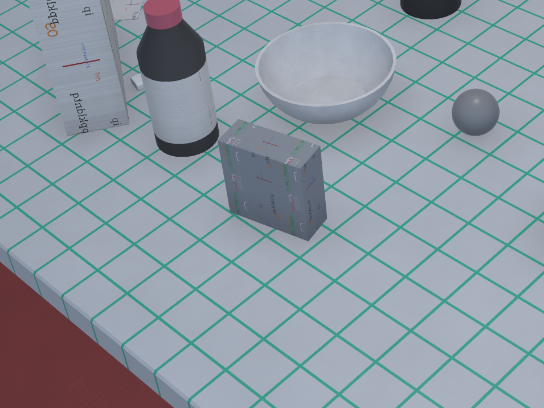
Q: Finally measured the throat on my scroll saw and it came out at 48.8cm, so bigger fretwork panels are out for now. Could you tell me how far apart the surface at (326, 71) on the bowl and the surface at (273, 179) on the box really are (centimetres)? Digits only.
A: 20.8
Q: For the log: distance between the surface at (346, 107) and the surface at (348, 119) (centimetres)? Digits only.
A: 3.2
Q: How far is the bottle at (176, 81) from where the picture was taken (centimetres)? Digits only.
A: 92.2
